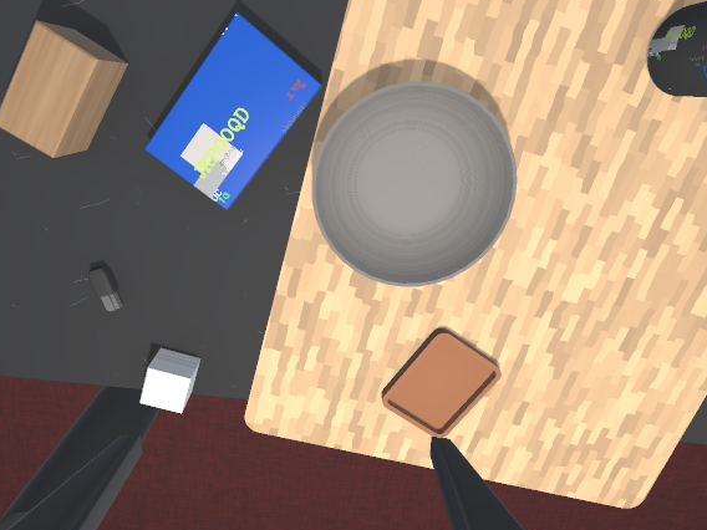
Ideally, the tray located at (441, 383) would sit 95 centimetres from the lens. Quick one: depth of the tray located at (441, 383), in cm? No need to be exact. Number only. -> 48
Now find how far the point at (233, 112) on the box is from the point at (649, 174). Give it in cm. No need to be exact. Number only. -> 35
